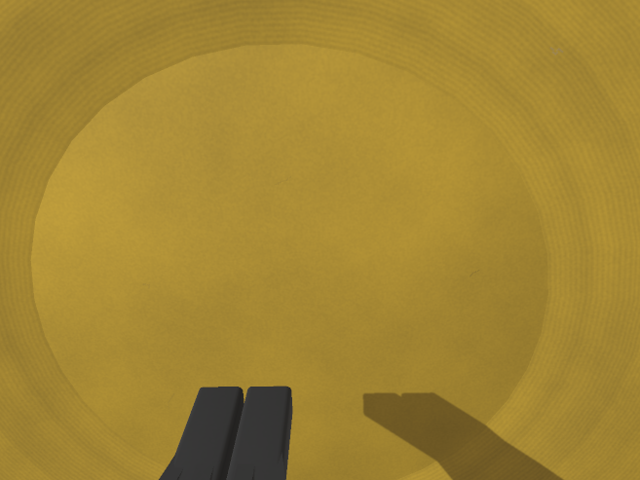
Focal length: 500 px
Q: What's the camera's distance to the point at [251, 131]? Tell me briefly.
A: Around 118 mm.
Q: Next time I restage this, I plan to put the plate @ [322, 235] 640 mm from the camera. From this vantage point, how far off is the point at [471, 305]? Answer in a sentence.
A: The depth is 135 mm.
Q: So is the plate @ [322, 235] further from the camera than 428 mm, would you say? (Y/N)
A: N.
